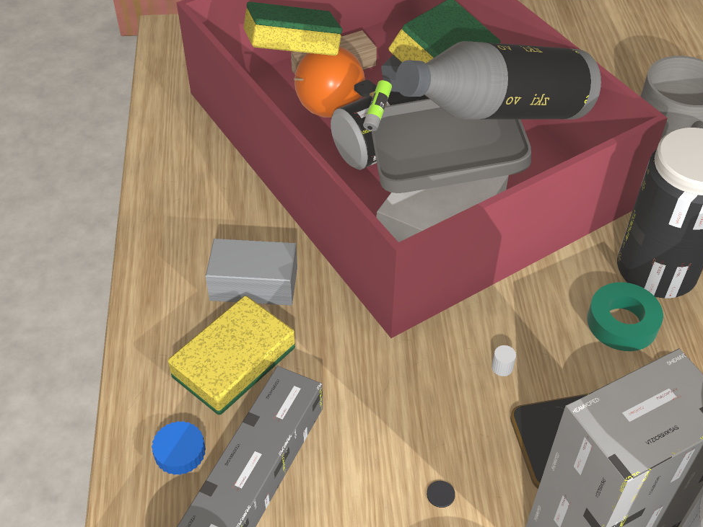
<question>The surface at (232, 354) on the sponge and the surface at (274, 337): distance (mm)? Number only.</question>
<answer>39</answer>
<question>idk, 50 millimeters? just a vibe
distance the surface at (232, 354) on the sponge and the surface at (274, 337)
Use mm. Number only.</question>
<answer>39</answer>
